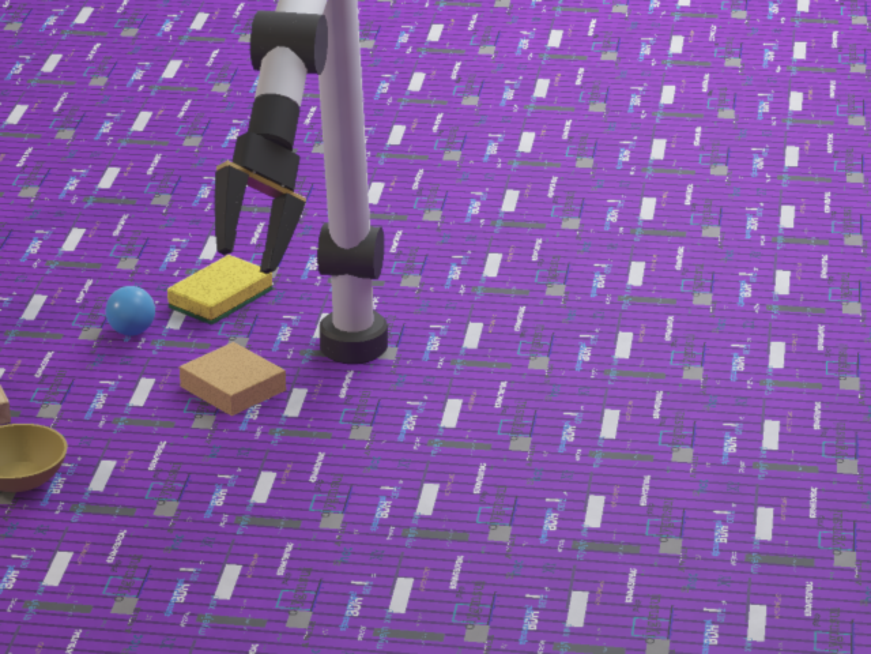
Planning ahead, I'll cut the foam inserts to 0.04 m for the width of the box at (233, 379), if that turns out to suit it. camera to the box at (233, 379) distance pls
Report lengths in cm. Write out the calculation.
Real span ≈ 8.9 cm
Endpoints: (196, 395), (269, 361)
Span in pixels = sqrt((269 - 196)^2 + (395 - 361)^2) = 81 px
Focal length ≈ 2660 px
Depth = focal length * real span / span in pixels = 2660 * 8.9 / 81 = 292.3 cm
